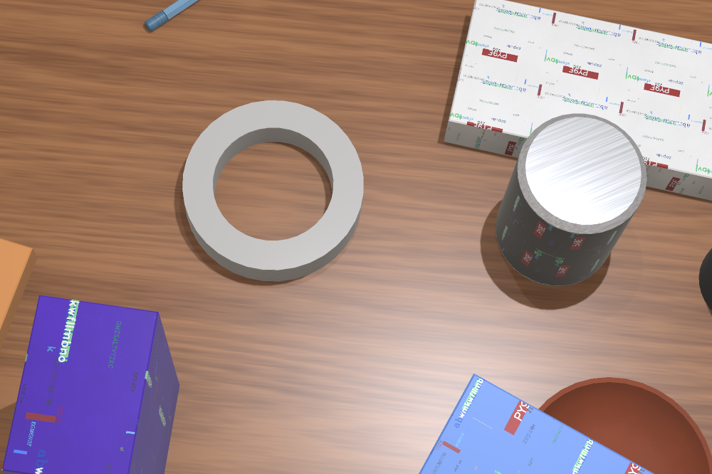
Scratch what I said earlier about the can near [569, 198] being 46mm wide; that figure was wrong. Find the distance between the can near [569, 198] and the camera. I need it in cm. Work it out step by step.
Real size ≈ 7.2 cm
Edges: (514, 167), (622, 232)
Apparent size = √((622 - 514)² + (232 - 167)²) = 126 px
Focal length ≈ 1560 px
Depth = focal length · real size / apparent size = 1560 · 7.2 / 126 = 89.1 cm
